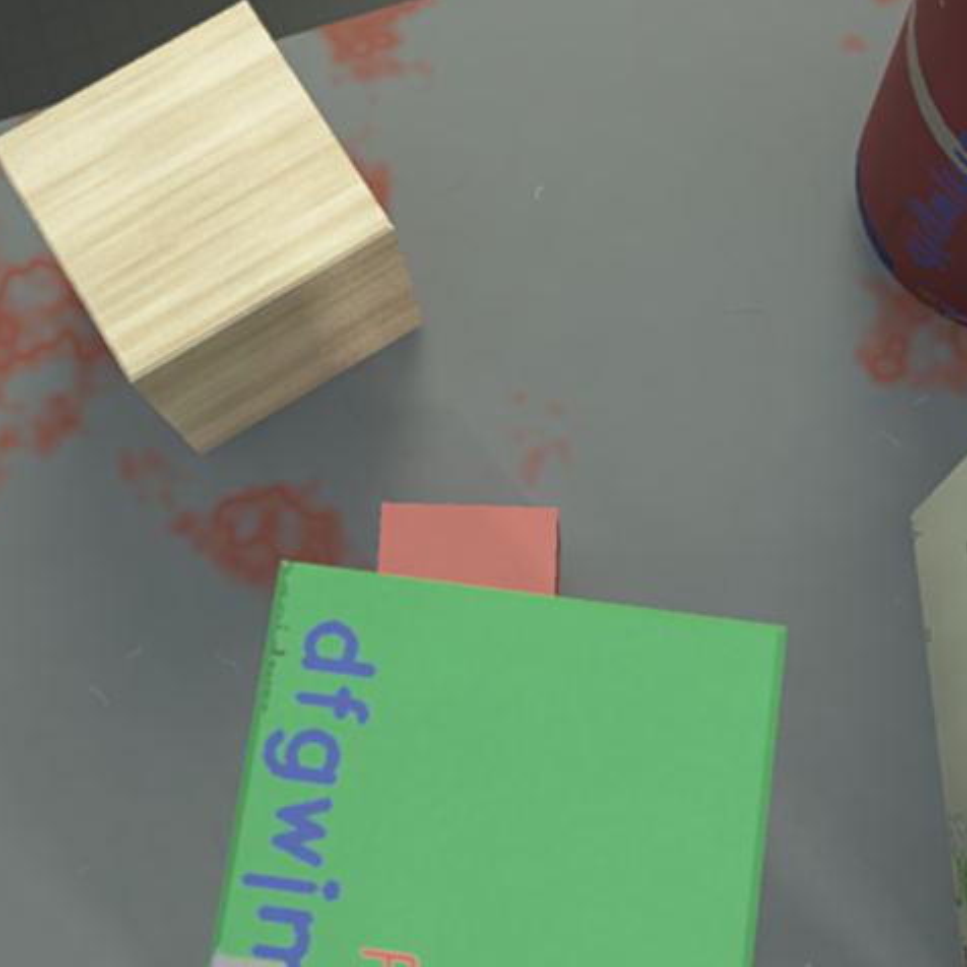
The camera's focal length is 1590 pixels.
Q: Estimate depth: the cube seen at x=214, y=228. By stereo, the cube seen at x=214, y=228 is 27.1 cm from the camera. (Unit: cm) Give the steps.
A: Distance from the camera = 27.1 cm (given)
No estimate is needed, so the answer is 27.1 cm.
